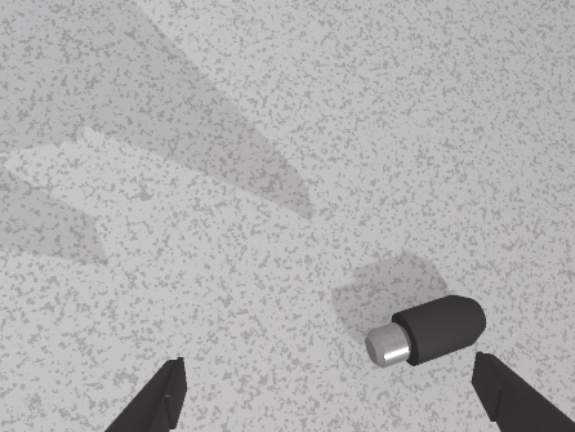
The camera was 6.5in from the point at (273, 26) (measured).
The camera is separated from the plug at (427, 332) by 5.2in.
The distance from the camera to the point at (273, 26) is 6.5in.
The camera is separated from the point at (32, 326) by 5.2in.
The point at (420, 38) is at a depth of 6.8in.
